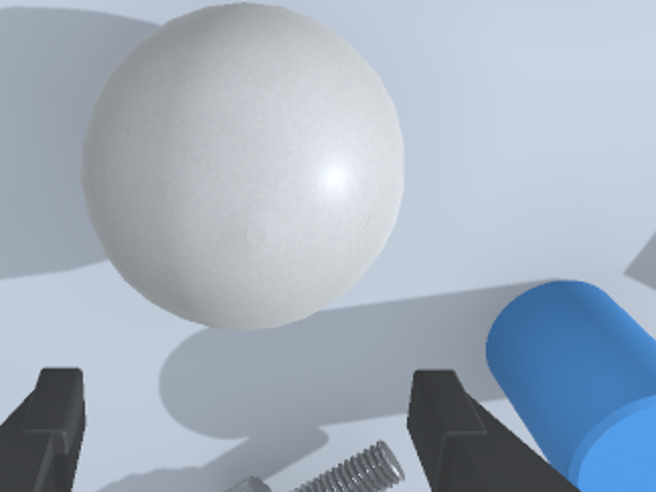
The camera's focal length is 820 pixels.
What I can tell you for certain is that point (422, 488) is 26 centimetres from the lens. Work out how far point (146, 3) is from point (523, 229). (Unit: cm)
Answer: 11.3 centimetres
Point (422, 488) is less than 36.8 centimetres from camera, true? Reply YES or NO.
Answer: YES
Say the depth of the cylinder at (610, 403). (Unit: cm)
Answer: 18.8 centimetres
